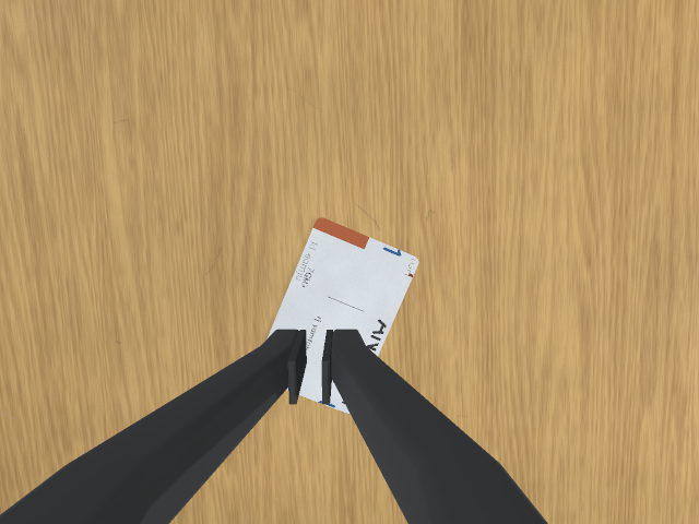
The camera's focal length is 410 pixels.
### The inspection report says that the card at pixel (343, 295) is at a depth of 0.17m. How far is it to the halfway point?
0.085m.

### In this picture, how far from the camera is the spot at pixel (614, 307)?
About 0.176m.

